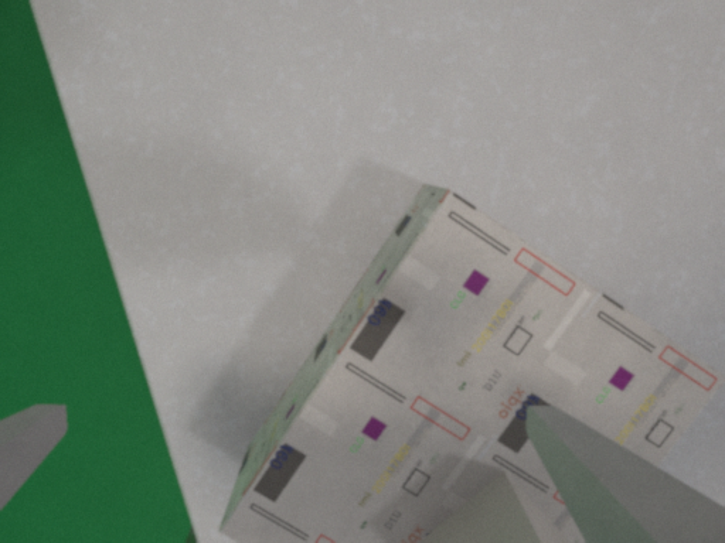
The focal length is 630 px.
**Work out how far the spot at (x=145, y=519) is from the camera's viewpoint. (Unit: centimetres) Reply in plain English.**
About 73.9 cm.

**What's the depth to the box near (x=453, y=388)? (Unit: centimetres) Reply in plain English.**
That's 20.6 cm.

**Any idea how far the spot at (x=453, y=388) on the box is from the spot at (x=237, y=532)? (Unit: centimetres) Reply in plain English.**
Just about 8.8 cm.

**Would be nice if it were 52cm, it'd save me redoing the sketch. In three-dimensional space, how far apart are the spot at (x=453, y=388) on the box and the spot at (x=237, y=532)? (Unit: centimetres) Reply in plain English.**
Around 8.8 cm.

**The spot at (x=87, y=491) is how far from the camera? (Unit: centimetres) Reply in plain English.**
Its depth is about 62.7 cm.

